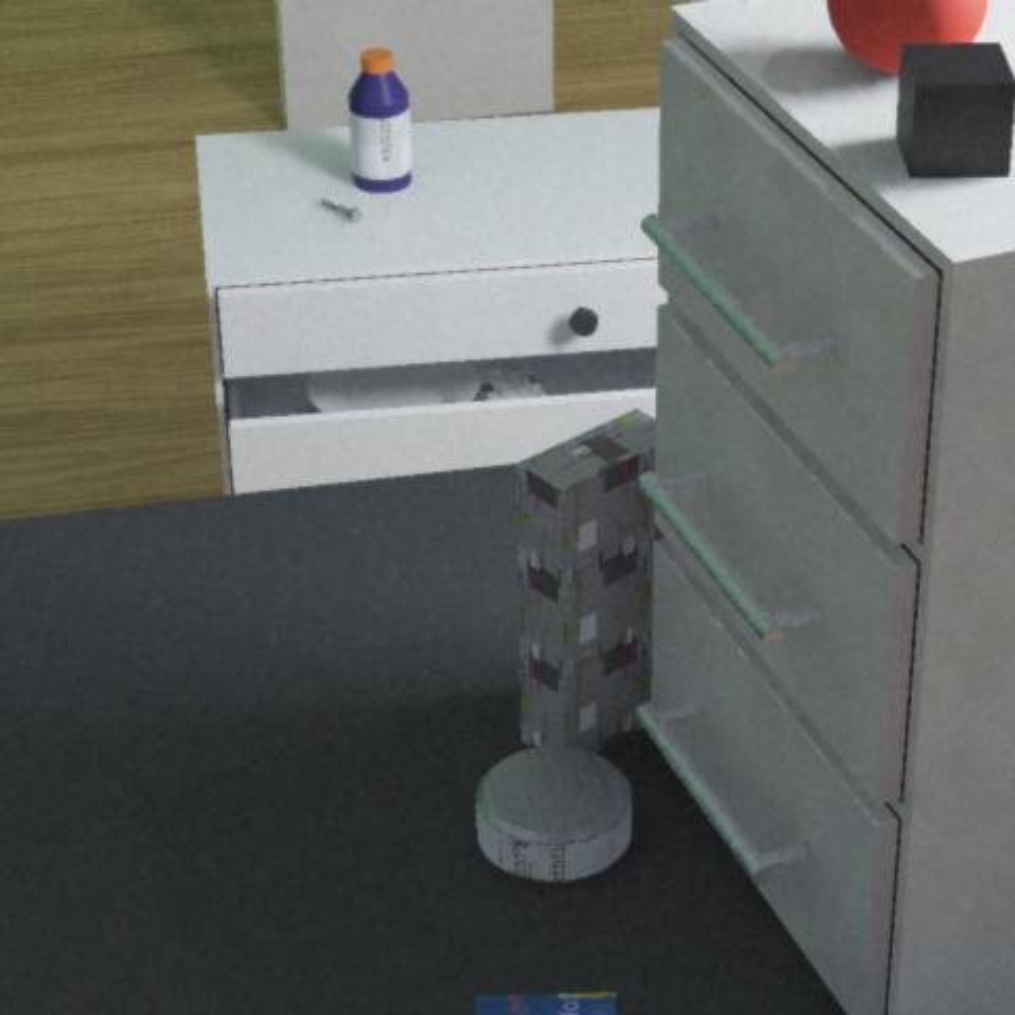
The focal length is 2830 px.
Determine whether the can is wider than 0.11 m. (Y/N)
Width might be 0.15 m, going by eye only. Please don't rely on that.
N
